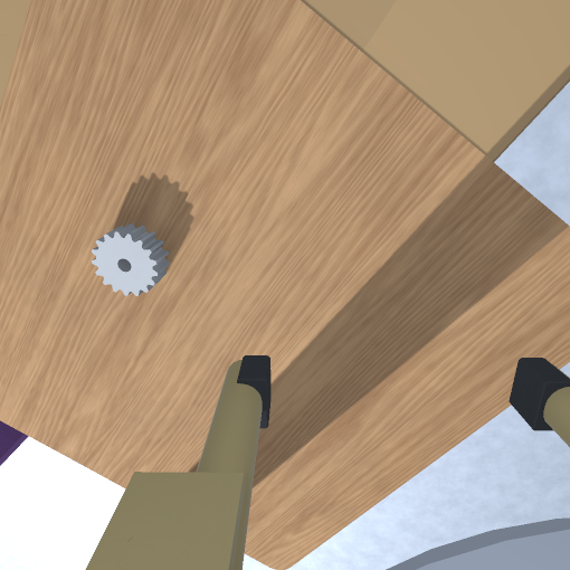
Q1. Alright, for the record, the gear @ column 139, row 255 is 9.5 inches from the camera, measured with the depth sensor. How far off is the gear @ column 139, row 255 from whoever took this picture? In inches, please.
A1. 9.5

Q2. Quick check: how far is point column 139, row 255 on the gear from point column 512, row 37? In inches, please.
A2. 9

